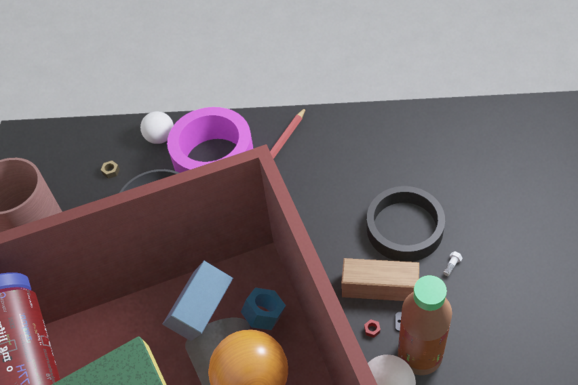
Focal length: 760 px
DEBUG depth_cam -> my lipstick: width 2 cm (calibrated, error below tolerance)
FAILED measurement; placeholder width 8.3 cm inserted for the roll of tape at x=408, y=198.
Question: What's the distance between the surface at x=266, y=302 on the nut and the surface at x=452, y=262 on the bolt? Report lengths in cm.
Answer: 22.1

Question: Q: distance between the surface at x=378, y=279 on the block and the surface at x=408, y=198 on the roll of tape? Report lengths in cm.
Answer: 13.5

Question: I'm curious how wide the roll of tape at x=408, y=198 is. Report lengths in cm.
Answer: 9.1

